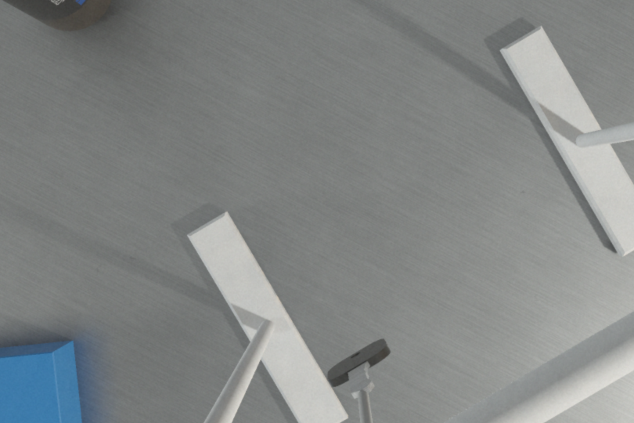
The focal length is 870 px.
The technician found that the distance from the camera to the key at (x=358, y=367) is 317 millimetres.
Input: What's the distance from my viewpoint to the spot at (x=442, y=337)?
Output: It's 666 millimetres away.
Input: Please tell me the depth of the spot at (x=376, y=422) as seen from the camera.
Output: The depth is 669 millimetres.
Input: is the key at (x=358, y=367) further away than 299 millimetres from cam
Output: Yes.
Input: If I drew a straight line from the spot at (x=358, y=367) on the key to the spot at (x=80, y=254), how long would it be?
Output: 406 millimetres
